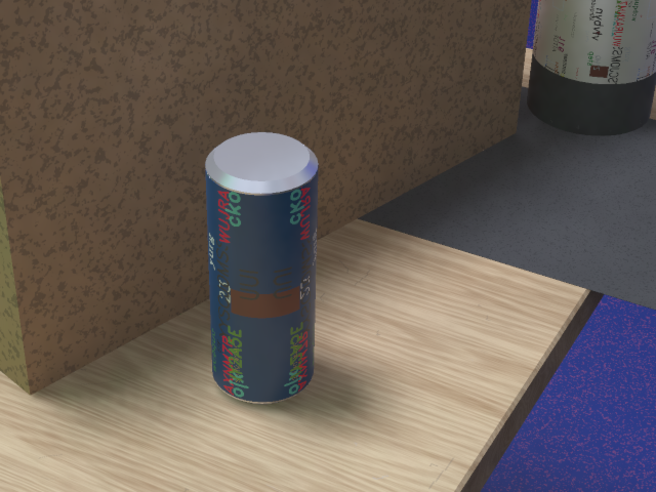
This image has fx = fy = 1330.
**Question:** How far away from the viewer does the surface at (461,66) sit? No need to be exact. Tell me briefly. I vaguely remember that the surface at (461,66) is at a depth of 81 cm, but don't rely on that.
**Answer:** In camera coordinates, the surface at (461,66) has a depth of 84 cm.

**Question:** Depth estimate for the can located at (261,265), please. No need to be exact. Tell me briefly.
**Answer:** In camera coordinates, the can located at (261,265) has a depth of 63 cm.

